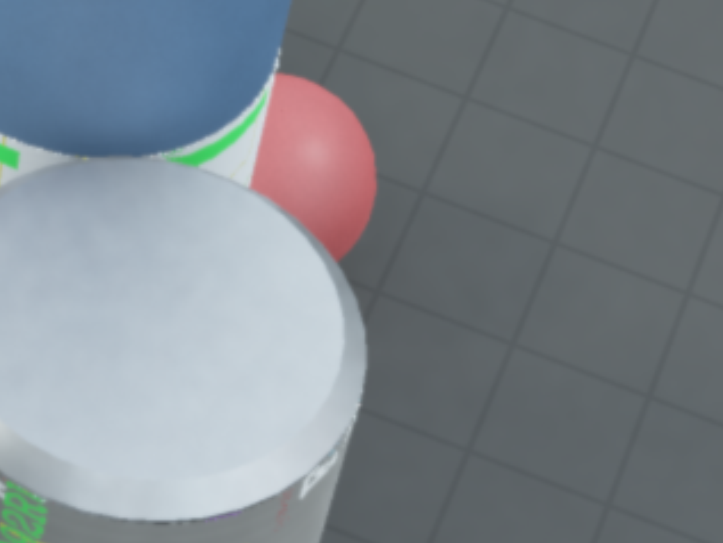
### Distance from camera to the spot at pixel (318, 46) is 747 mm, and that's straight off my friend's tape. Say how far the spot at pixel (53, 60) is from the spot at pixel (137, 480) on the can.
~71 mm.

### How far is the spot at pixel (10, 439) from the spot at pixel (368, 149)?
~190 mm.

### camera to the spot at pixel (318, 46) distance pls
747 mm.

